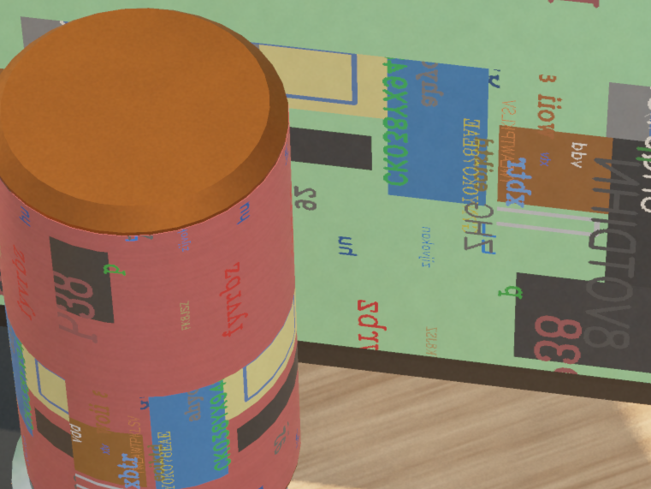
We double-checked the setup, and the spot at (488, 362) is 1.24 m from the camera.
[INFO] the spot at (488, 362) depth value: 1.24 m
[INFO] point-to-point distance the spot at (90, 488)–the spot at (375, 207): 0.25 m
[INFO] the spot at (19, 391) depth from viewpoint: 0.97 m
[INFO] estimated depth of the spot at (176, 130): 0.9 m
